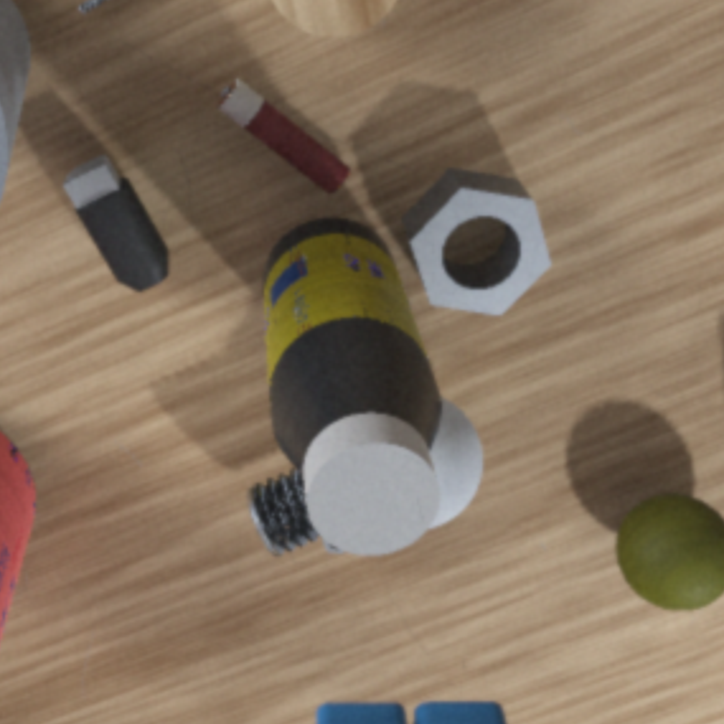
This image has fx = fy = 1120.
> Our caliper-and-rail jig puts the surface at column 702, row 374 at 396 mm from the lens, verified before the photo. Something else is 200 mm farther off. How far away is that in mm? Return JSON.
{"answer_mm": 596}
